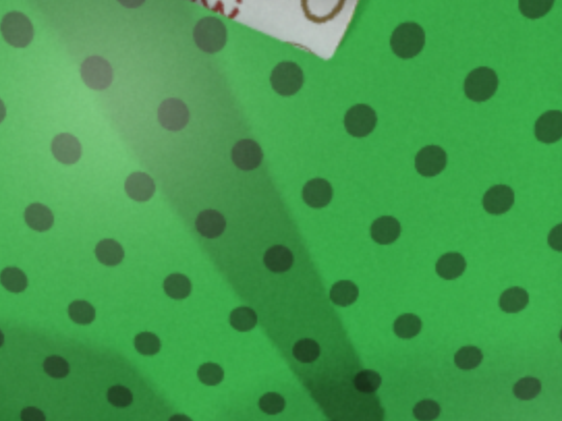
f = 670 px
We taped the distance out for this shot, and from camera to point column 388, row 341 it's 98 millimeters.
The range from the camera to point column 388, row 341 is 98 millimeters.
